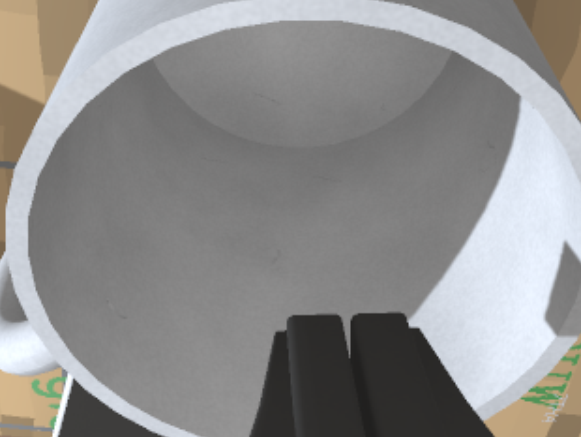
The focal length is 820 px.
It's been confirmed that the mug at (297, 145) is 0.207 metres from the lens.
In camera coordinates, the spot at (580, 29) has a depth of 0.193 metres.
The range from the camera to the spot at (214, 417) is 0.135 metres.
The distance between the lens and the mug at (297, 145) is 0.207 metres.
